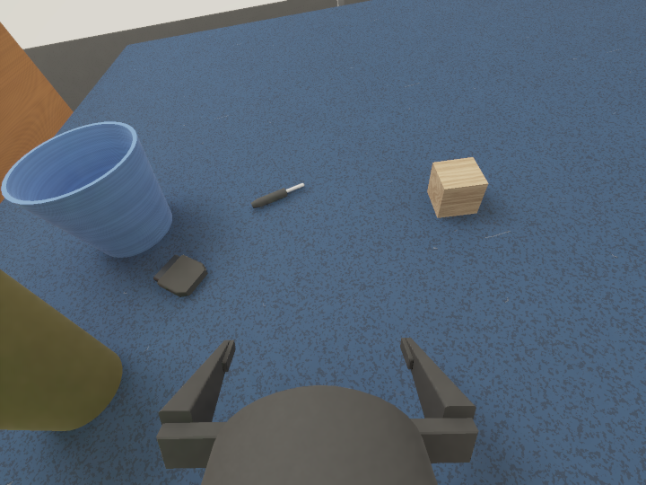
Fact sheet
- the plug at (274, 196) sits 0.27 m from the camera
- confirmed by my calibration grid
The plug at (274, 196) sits 0.27 m from the camera.
